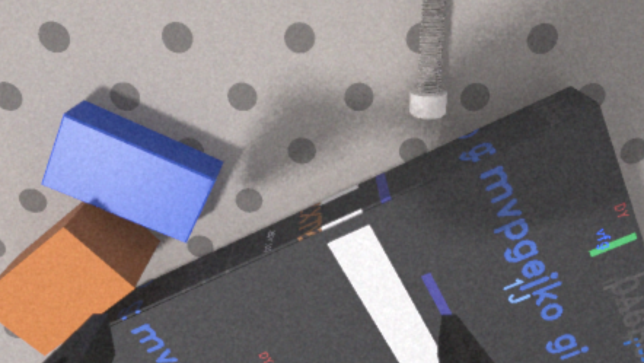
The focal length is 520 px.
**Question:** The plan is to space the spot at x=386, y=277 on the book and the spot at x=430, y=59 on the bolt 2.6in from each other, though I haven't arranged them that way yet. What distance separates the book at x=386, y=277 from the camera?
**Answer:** ~7.6in

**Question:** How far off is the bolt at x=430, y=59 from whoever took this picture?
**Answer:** ~6.6in

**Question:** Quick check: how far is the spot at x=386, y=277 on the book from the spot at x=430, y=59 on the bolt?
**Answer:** ~3.1in

